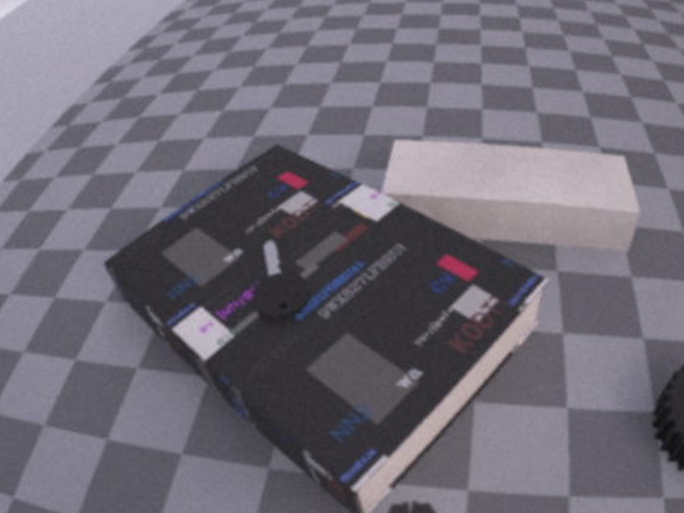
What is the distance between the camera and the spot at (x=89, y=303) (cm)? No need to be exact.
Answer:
32 cm.
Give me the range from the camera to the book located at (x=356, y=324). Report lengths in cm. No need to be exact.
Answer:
24 cm.
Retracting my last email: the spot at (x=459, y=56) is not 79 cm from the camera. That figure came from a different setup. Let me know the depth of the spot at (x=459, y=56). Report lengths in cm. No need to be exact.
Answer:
49 cm.
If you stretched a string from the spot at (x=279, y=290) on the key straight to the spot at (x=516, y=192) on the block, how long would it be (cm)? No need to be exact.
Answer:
14 cm.
